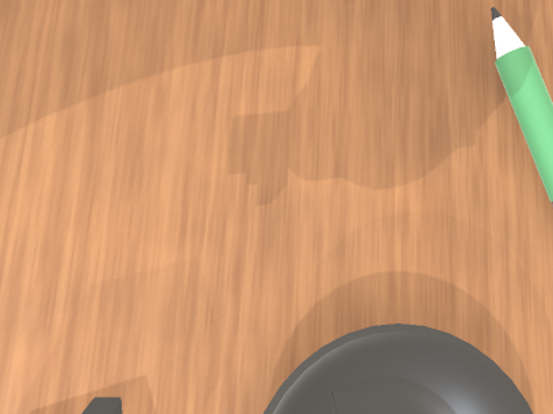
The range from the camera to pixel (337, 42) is 28 centimeters.
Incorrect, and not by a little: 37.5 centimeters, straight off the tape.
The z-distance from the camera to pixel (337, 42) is 37.5 centimeters.
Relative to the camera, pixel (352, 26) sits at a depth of 38.1 centimeters.
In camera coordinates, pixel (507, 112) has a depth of 39.6 centimeters.
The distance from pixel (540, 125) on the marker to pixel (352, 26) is 14.2 centimeters.
